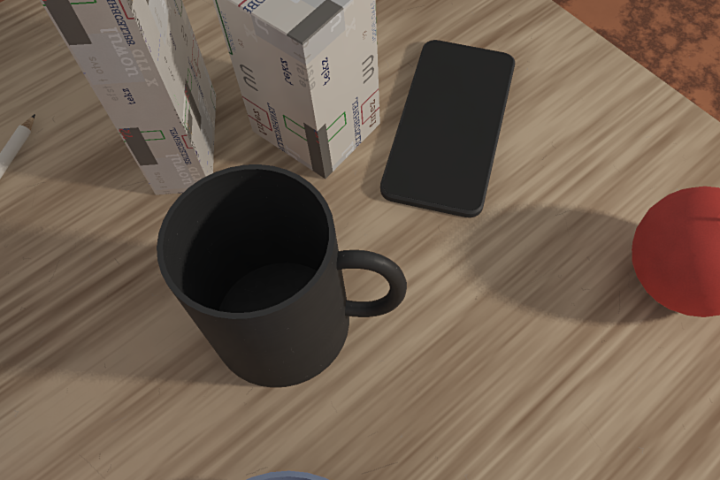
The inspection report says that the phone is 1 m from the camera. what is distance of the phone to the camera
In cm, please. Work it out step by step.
Distance ≈ 100.0 cm (given)
There's nothing to calculate: the depth is 100.0 cm.
